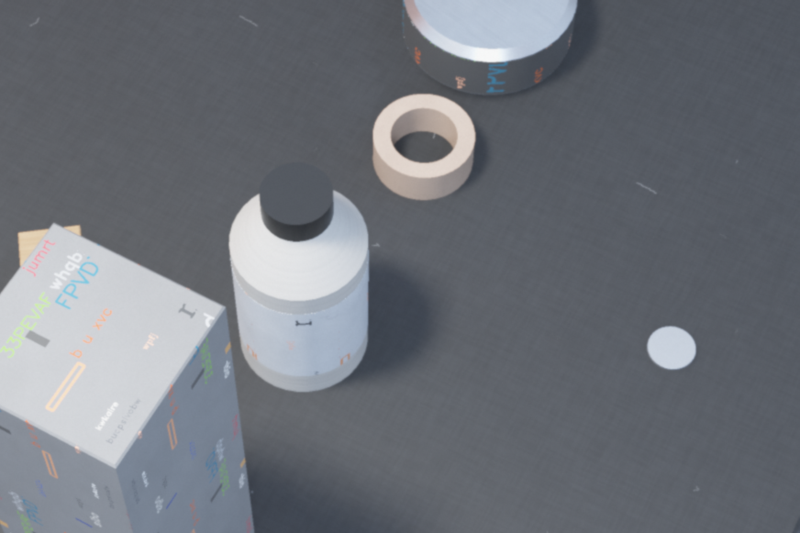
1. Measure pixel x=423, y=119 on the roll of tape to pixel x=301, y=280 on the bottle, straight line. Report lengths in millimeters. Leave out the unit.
168
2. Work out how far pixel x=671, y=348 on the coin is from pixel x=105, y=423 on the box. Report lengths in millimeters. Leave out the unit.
328
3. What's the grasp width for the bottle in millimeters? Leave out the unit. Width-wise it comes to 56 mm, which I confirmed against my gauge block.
56
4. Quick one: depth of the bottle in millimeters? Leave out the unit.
767
